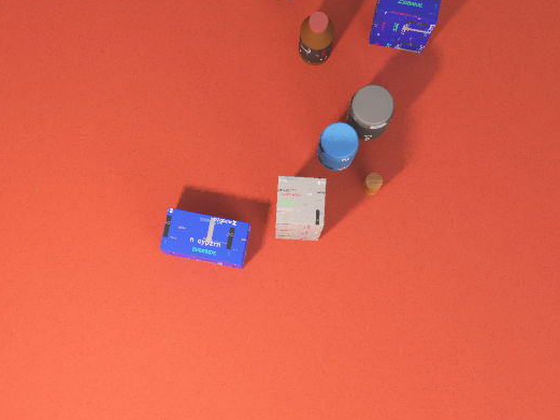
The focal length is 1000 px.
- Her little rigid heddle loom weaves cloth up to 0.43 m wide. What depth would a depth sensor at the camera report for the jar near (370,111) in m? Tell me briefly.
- I'd estimate 1.6 m.
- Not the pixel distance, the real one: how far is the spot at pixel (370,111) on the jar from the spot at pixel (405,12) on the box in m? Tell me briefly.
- Looks like 0.16 m.
